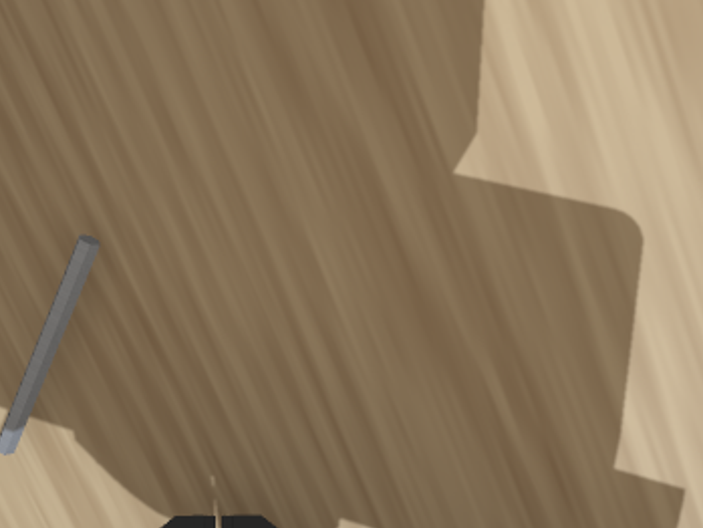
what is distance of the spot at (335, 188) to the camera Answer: Looks like 95mm.
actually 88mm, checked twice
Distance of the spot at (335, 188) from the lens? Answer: It's 88mm away.
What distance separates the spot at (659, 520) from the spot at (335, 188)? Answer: I get 61mm.
